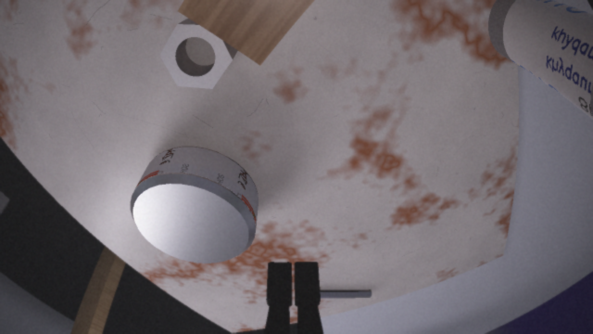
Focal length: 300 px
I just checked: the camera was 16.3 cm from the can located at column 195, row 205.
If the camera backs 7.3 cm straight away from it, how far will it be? It works out to 23.6 cm.
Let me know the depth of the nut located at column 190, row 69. Depth: 13.9 cm.
